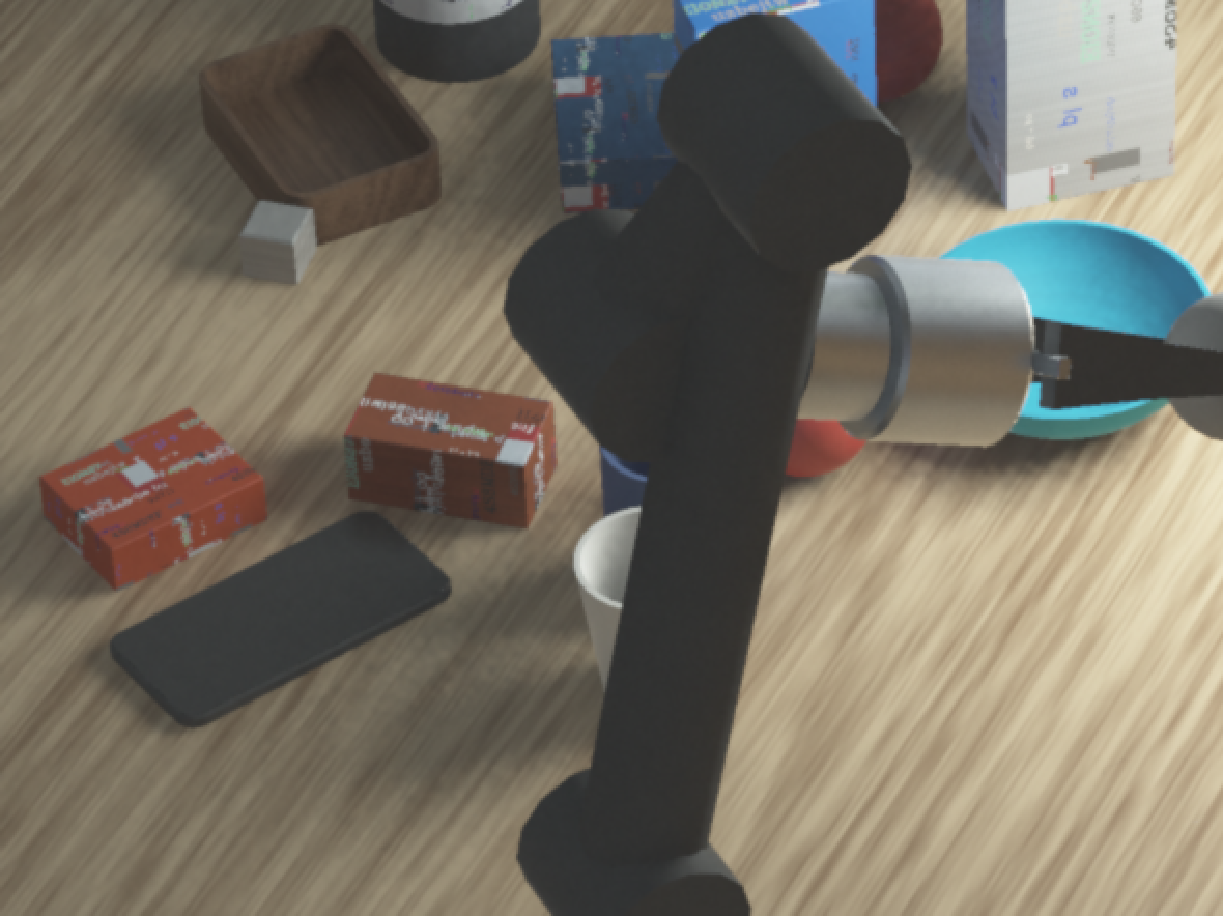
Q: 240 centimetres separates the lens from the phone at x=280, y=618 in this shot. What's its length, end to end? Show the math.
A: Depth ~ 240.0 cm (as stated)
Endpoints: (143, 688), (417, 549)
Span in pixels = sqrt((417 - 143)**2 + (688 - 549)**2) = 307 px
Focal length ~ 6910 px
Actual span = depth * span in pixels / focal length = 240.0 * 307 / 6910 = 10.7 cm
